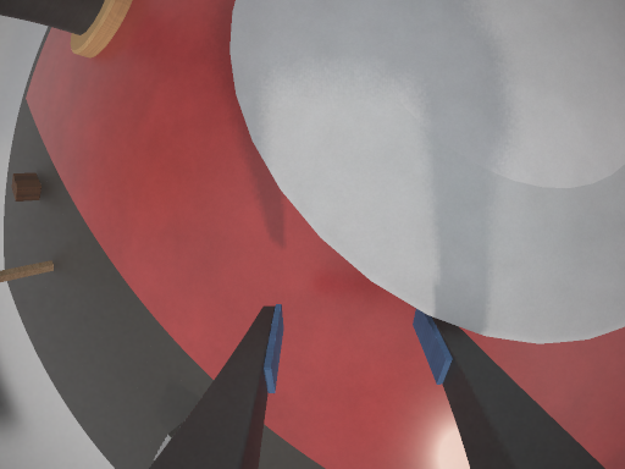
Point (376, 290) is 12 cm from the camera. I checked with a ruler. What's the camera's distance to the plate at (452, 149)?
9.9 cm from the camera.
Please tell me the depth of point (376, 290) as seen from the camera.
You said it's 12 cm.
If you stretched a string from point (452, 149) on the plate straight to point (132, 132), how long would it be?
Straight line: 19.1 cm.
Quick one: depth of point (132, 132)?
That's 16.5 cm.
